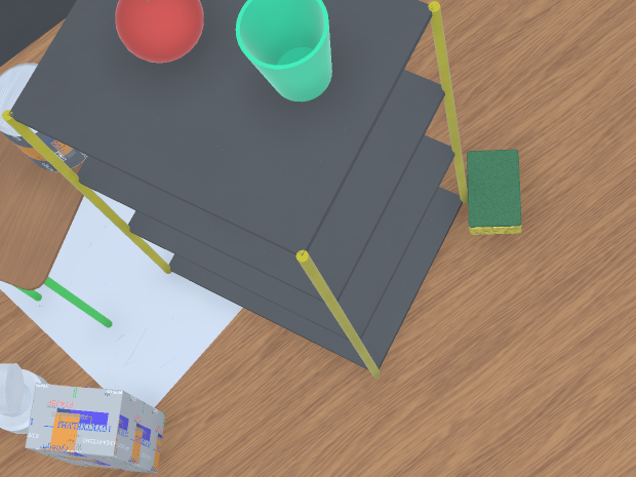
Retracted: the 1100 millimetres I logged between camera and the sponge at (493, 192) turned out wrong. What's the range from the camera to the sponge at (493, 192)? 1412 millimetres
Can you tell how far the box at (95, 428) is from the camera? 1276 millimetres
